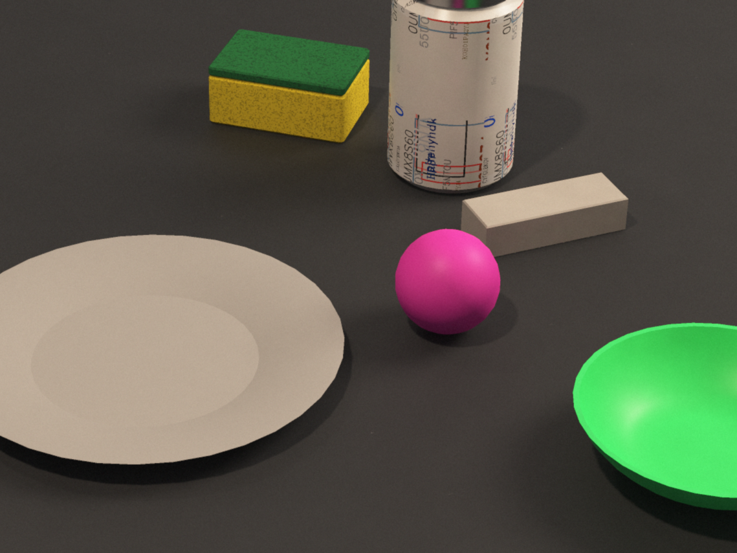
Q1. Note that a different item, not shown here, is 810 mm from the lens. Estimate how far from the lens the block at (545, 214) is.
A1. about 1185 mm

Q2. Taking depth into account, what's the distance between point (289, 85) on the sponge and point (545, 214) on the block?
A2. about 197 mm

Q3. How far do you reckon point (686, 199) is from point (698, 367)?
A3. about 200 mm

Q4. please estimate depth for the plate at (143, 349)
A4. about 1095 mm

